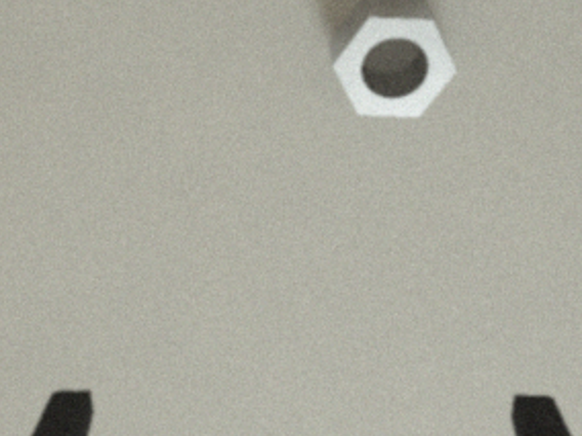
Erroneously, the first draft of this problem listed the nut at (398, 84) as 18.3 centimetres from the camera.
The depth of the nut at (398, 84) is 31.6 centimetres.
